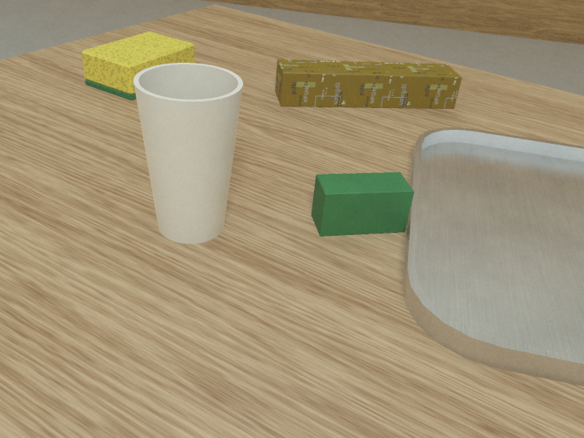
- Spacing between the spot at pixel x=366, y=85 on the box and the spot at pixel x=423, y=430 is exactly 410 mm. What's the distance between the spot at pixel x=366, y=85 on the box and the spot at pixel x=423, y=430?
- 410 mm
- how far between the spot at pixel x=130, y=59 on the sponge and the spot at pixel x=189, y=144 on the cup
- 285 mm
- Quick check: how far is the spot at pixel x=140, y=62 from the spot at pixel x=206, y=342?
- 362 mm
